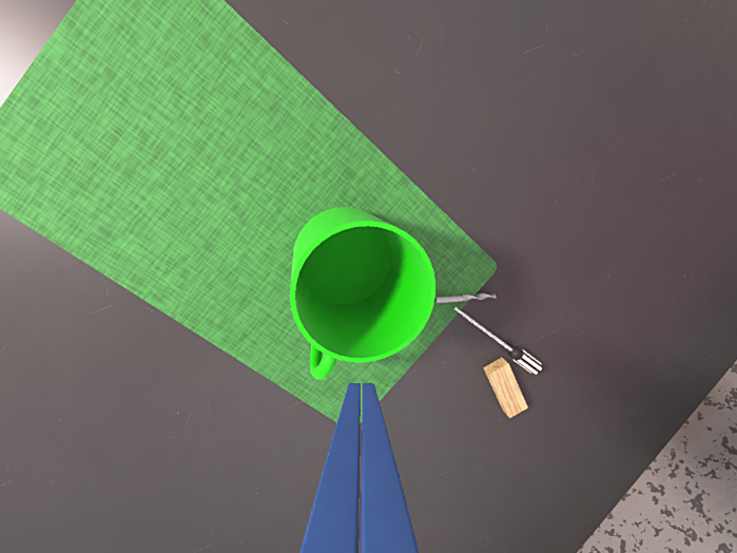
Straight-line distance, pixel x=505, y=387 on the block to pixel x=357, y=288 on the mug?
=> 190 millimeters
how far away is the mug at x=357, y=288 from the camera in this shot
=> 334 millimeters
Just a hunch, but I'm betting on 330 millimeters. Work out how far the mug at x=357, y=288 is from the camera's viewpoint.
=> 334 millimeters
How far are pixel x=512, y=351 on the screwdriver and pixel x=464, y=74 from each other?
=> 263 millimeters
